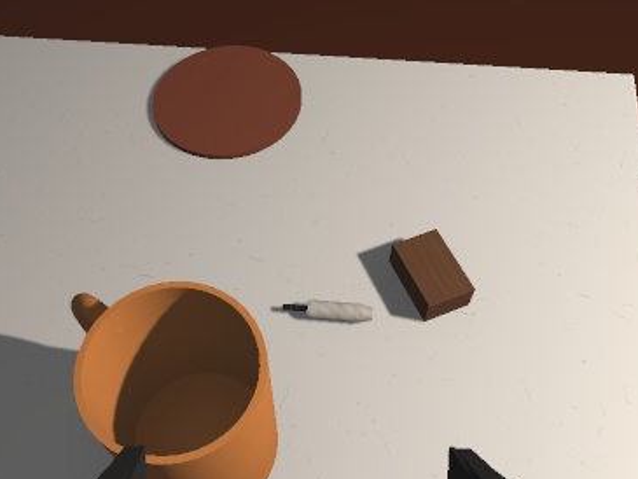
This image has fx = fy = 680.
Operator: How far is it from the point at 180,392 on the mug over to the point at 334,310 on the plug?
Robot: Approx. 9 cm
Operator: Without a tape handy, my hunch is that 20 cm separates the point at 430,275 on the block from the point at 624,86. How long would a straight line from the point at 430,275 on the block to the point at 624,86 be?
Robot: Approx. 21 cm
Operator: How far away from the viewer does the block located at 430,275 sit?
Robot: Approx. 38 cm
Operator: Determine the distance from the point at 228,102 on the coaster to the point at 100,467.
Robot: Approx. 25 cm
